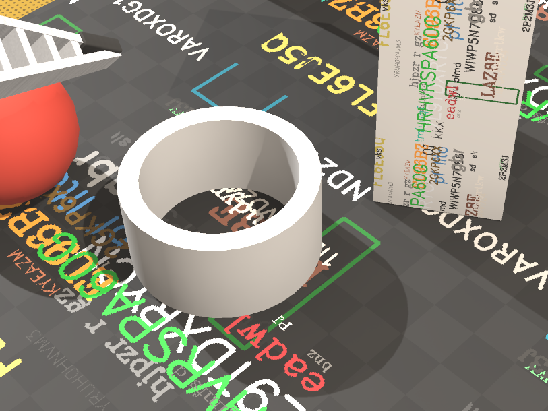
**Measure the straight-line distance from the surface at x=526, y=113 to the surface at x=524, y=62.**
0.133 m

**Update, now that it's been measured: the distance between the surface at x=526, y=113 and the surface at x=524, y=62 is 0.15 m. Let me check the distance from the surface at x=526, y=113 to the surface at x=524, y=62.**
0.15 m

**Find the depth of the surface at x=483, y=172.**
0.572 m

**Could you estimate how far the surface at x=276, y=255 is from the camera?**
0.534 m

